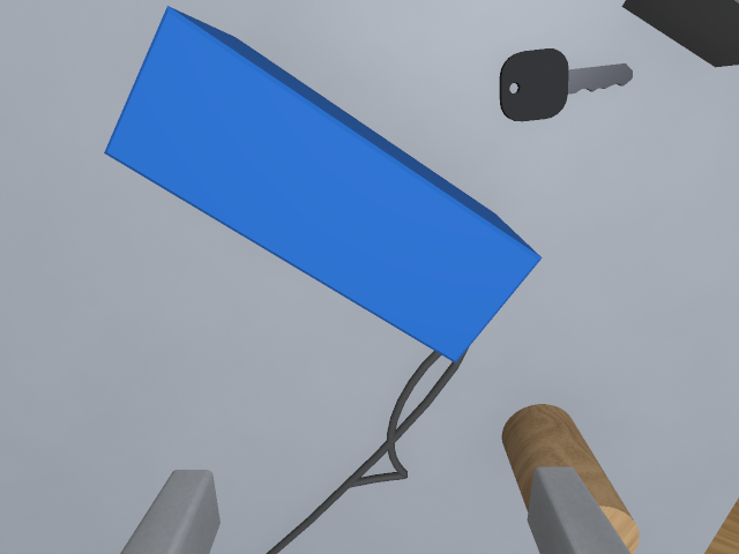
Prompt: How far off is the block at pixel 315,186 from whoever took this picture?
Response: 13.5 cm

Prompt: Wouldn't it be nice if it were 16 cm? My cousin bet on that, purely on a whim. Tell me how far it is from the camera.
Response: 13.5 cm

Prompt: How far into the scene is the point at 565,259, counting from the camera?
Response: 20.9 cm

